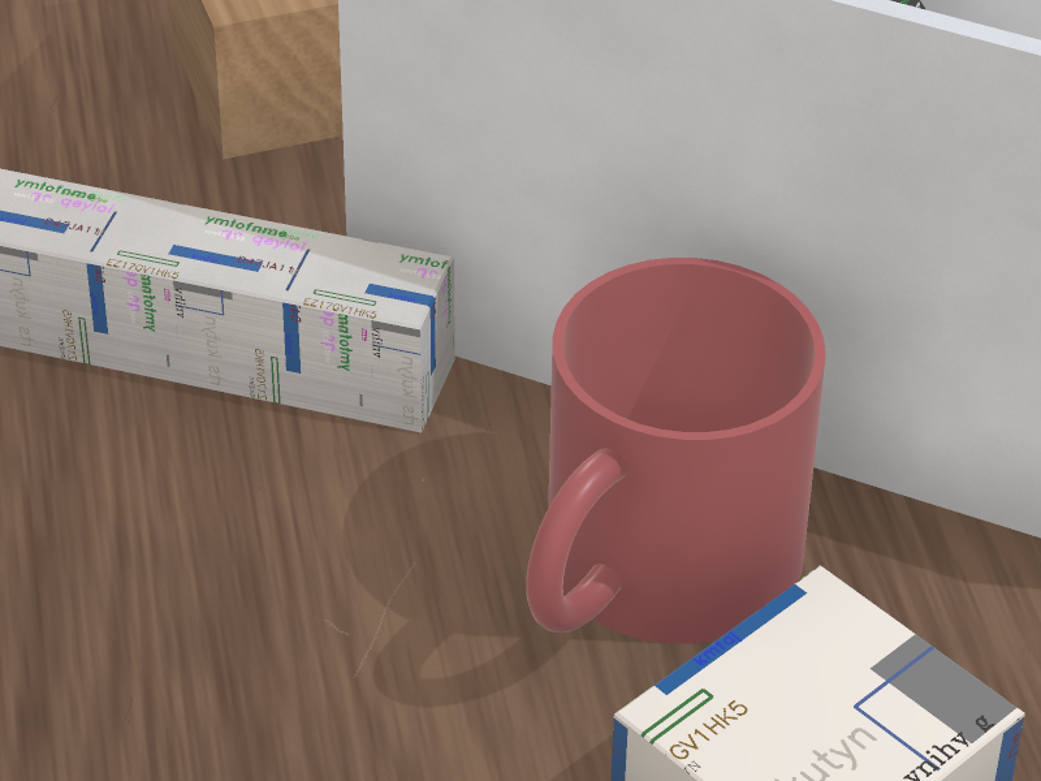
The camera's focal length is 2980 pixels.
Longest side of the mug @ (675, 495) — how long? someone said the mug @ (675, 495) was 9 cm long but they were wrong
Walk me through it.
Distance from the camera ≈ 85.0 cm
Endpoints: (657, 640), (698, 258)
Span in pixels = sqrt((698 - 657)^2 + (640 - 258)^2) = 384 px
True span = distance from the camera * span in pixels / focal length = 85.0 * 384 / 2980 = 11.0 cm
